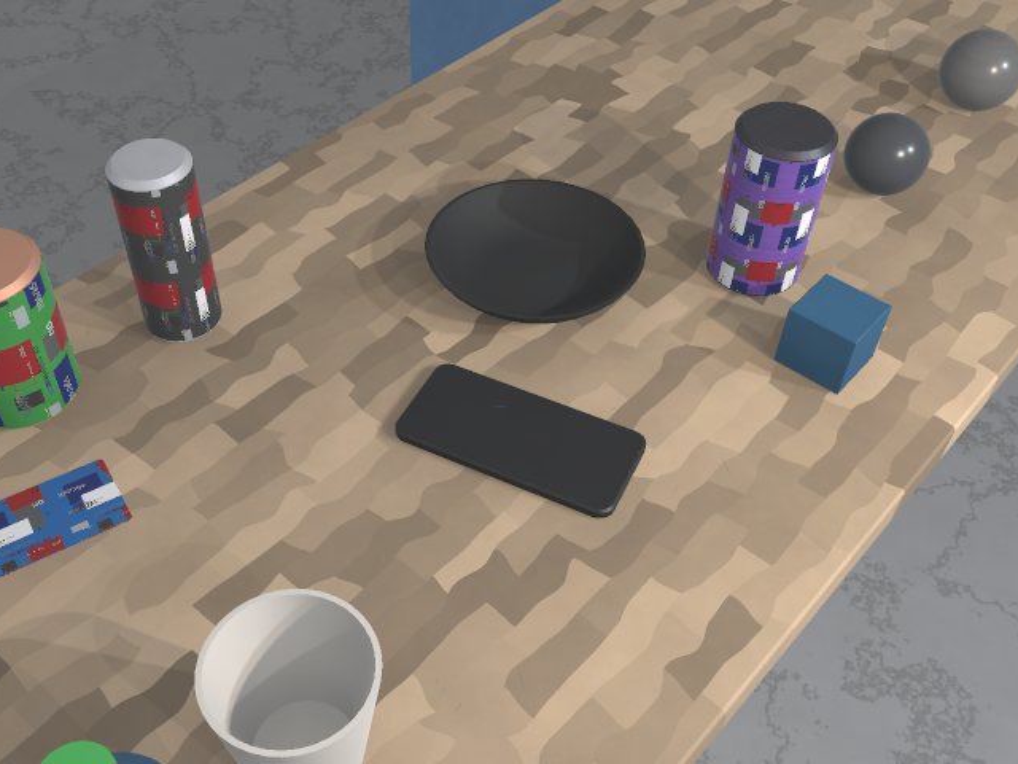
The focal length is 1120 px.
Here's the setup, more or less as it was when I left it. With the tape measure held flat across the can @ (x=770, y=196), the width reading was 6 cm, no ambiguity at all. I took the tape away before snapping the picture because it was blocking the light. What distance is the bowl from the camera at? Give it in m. 0.782m
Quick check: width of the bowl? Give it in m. 0.147m
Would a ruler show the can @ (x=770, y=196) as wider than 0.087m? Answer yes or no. No
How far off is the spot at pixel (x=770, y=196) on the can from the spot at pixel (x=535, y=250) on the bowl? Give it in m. 0.166m
